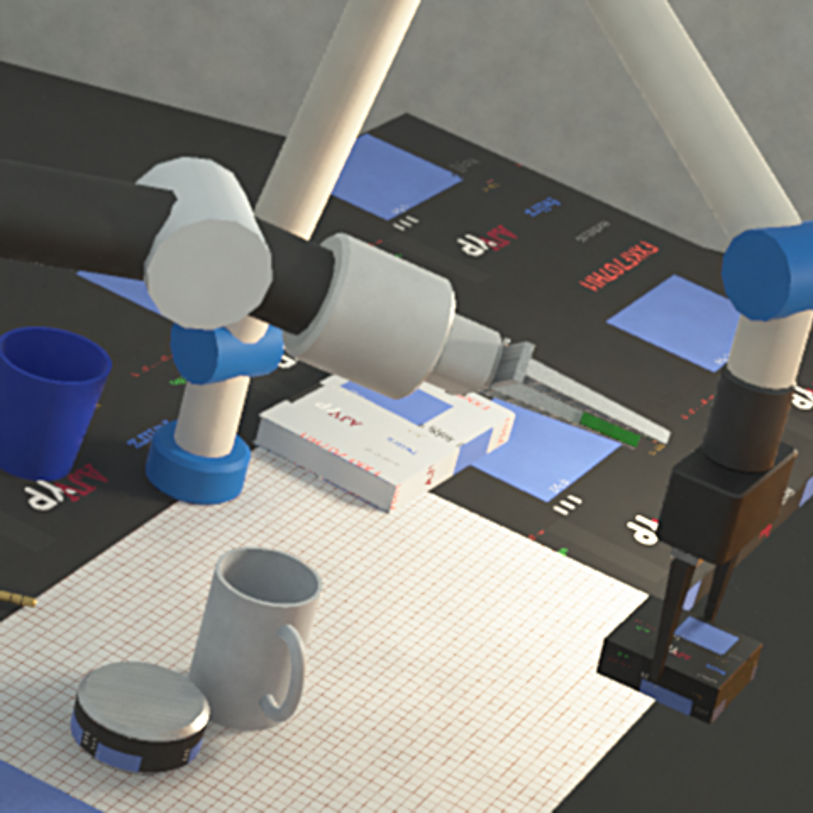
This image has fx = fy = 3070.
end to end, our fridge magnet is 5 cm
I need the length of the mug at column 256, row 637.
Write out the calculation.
Depth ≈ 204.4 cm
Edge pixels: (234, 729), (278, 551)
Size in pixels = √((278 - 234)² + (729 - 551)²) = 183 px
Real size = depth × size in pixels / focal length = 204.4 × 183 / 3070 = 12.2 cm
